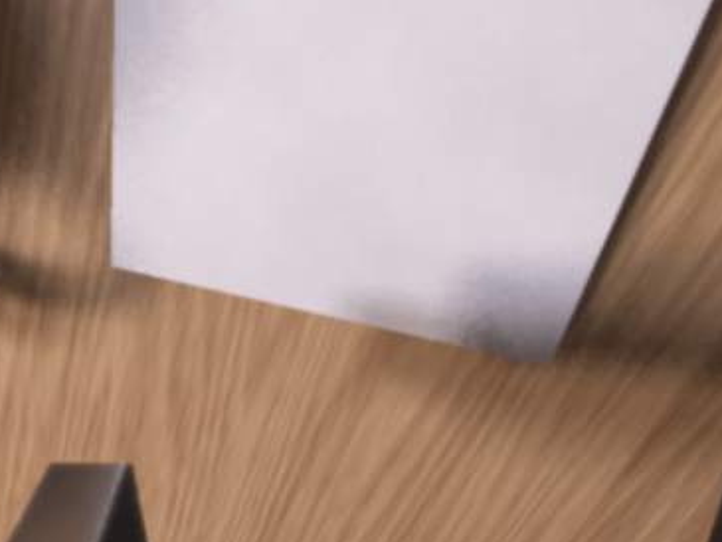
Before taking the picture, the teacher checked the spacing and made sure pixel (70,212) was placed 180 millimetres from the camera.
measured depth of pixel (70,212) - 180 millimetres.
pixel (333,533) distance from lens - 230 millimetres.
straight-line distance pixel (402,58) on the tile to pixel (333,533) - 146 millimetres.
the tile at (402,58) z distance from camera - 142 millimetres.
